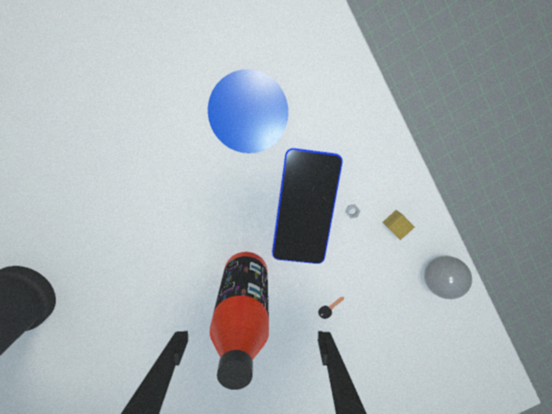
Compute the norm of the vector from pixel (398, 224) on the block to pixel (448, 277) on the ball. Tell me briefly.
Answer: About 8.8 centimeters, straight-line.
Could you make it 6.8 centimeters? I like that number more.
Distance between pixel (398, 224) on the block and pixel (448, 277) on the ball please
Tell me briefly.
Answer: About 8.8 centimeters apart.
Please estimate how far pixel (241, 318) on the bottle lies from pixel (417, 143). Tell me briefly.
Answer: Roughly 100.4 centimeters in a straight line.
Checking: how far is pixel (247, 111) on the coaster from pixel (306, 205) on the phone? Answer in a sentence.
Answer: They're about 13.6 centimeters apart.
